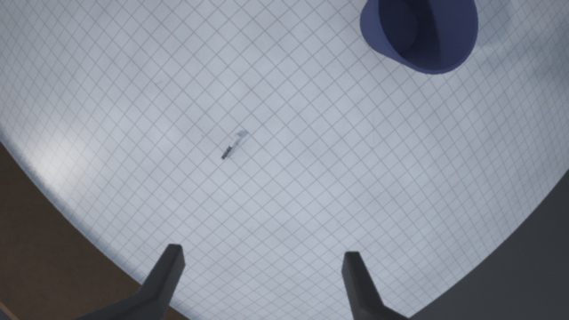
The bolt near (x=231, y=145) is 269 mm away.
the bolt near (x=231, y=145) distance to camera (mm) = 269
